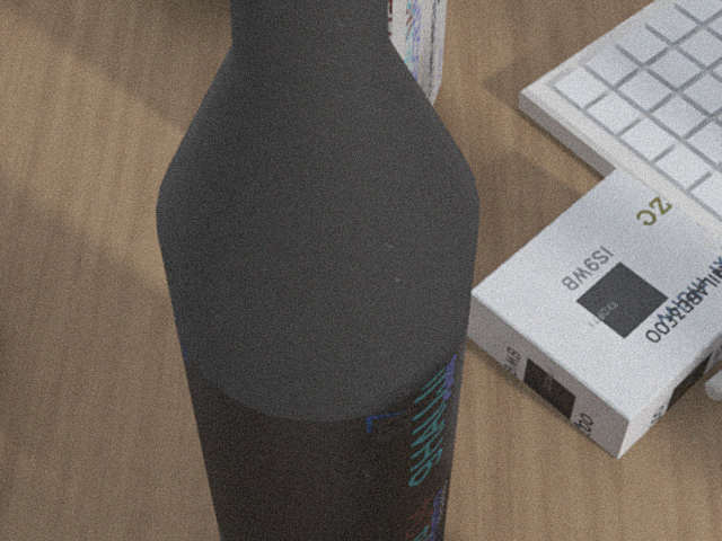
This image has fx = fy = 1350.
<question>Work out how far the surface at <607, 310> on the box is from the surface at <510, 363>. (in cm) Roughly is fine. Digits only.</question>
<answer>4</answer>
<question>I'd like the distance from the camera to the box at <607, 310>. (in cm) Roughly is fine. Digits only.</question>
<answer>49</answer>
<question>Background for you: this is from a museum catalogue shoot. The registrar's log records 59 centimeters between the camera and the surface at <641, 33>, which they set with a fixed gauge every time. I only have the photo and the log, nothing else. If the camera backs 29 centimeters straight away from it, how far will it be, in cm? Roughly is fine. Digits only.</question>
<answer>88</answer>
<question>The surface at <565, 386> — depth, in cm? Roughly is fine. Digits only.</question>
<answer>48</answer>
